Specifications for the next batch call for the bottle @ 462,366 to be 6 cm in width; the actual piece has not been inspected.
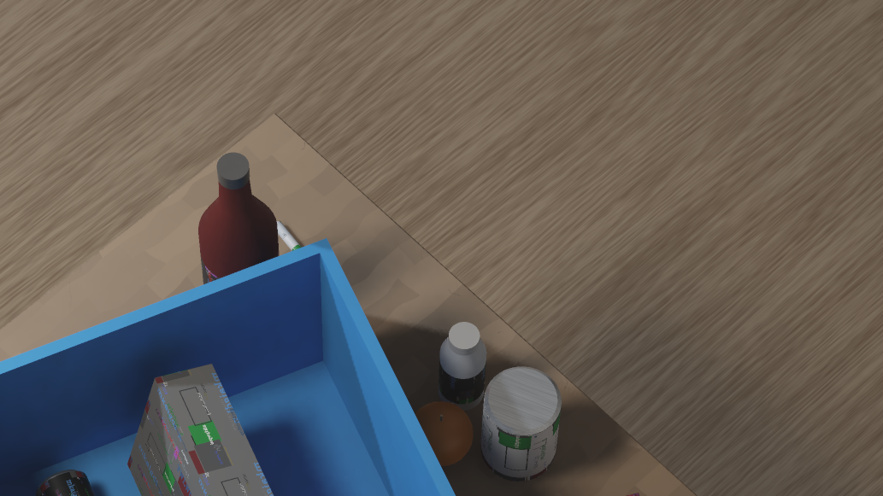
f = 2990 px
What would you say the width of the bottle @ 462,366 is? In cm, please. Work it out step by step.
Depth ~ 289.8 cm
Endpoints: (440, 365), (485, 367)
Size in pixels = sqrt((485 - 440)**2 + (367 - 365)**2) = 45 px
True size = depth * size in pixels / focal length = 289.8 * 45 / 2990 = 4.4 cm
